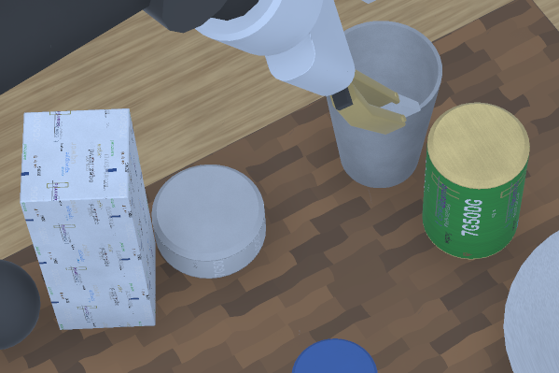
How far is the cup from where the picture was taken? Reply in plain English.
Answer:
About 1.34 m.
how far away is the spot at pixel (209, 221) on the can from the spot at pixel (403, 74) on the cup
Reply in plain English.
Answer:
I get 0.187 m.
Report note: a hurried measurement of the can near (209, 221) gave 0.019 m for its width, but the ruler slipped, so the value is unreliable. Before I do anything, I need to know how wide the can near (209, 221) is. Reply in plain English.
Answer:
Around 0.084 m across.
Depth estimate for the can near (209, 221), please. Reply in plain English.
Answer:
Somewhere near 1.31 m.
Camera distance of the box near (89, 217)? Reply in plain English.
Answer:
That's 1.165 m.
